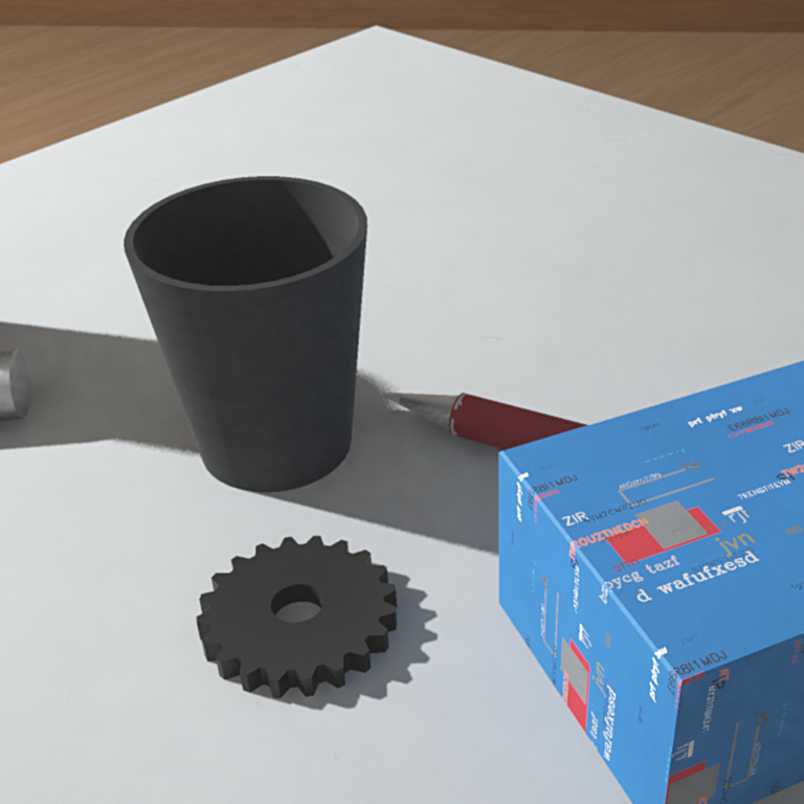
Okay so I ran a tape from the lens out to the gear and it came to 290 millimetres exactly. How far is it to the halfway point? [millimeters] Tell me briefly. That comes to 145 millimetres.
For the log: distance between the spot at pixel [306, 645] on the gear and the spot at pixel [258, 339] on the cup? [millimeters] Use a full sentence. The distance from the spot at pixel [306, 645] on the gear to the spot at pixel [258, 339] on the cup is 78 millimetres.
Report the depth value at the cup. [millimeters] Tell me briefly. The depth of the cup is 307 millimetres.
